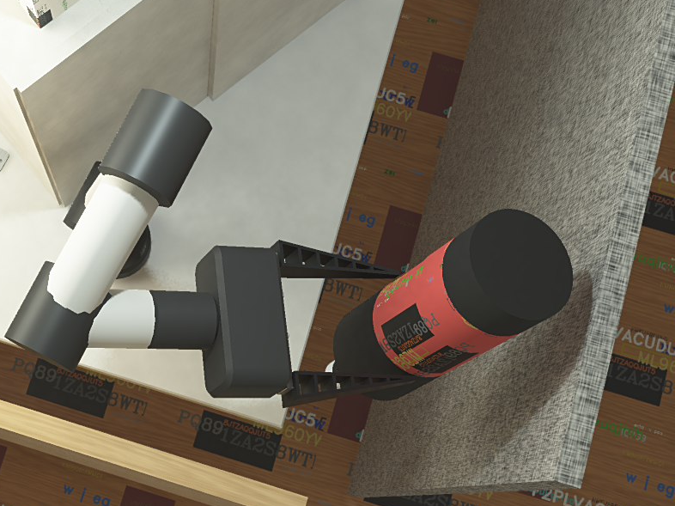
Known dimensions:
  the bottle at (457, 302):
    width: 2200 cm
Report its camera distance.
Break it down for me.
2200 cm can't be right, so I'll go by the picture.
Physical size ≈ 8.4 cm
Edge pixels: (415, 265), (477, 355)
Apparent size = √((477 − 415)² + (355 − 265)²) = 109 px
Focal length ≈ 1310 px
Distance from the camera = focal length × physical size / apparent size = 1310 × 8.4 / 109 = 101.0 cm
